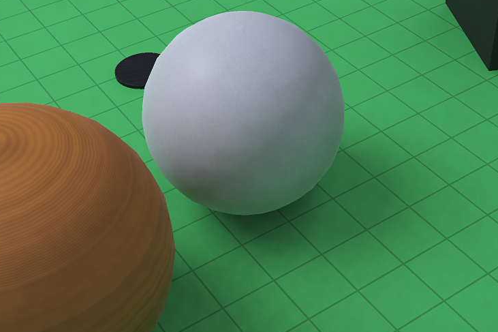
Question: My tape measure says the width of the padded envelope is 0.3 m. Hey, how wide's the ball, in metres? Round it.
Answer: 0.06 m.

